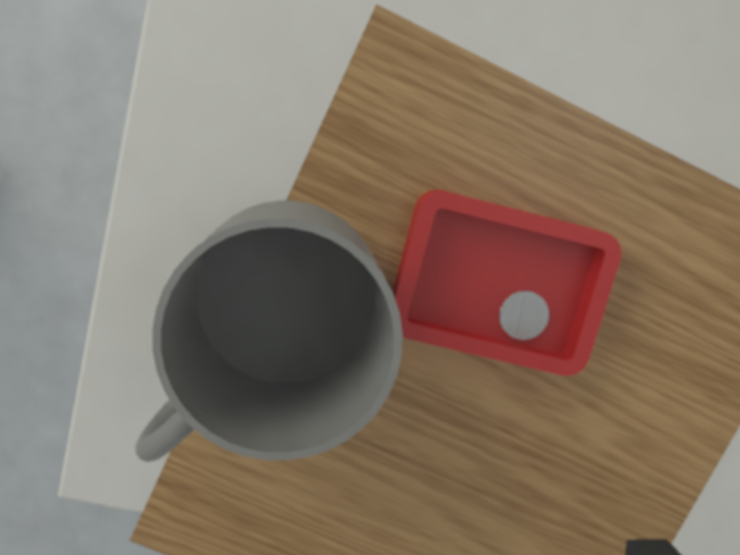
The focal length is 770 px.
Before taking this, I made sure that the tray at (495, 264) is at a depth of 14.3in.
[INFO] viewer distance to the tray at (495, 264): 14.3in
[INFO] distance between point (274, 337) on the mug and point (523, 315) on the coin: 4.6in
